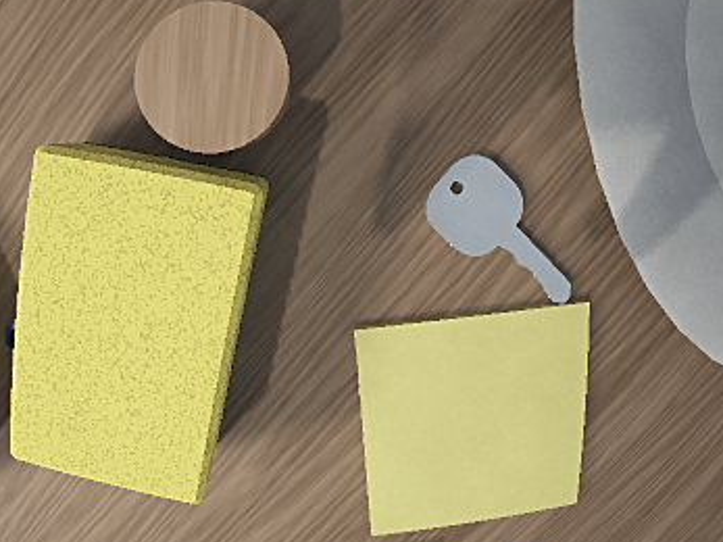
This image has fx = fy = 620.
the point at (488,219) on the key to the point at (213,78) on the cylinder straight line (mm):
90
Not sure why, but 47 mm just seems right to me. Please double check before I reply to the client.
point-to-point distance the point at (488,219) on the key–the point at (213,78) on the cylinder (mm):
90
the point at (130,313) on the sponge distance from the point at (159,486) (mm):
51
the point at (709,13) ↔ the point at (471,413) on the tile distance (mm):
158
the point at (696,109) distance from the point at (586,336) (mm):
85
